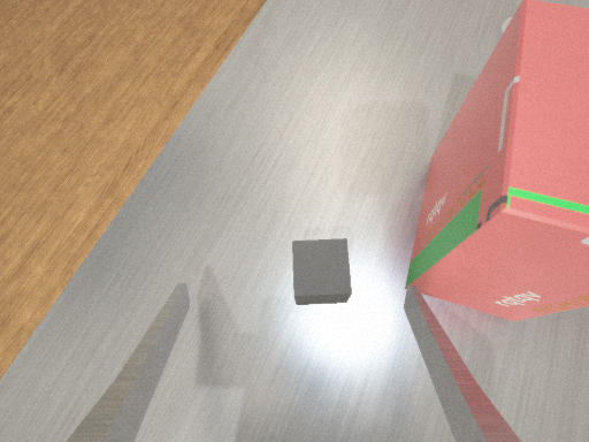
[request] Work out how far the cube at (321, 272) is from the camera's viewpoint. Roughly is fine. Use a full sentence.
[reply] The range from the camera to the cube at (321, 272) is 0.12 m.
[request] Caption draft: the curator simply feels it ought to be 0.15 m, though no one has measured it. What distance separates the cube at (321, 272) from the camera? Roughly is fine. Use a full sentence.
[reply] The camera is separated from the cube at (321, 272) by 0.12 m.
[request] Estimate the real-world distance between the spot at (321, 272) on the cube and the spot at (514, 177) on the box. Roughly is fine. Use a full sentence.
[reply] Measured in 3D, the distance from the spot at (321, 272) on the cube to the spot at (514, 177) on the box is 0.07 m.
